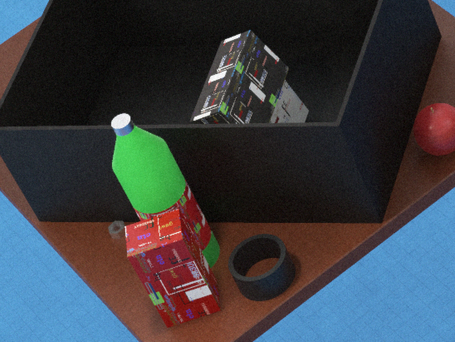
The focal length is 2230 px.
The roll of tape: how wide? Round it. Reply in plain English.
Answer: In reality, the roll of tape is 0.1 m wide.
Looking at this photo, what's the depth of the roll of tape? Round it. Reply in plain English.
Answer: The scene depth at the roll of tape is 3.4 m.
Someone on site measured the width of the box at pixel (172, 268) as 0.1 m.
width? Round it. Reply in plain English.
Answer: Width-wise, the box at pixel (172, 268) comes in at 0.1 m.
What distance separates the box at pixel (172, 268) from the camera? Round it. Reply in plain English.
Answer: The box at pixel (172, 268) has a depth from the camera of 3.3 m.
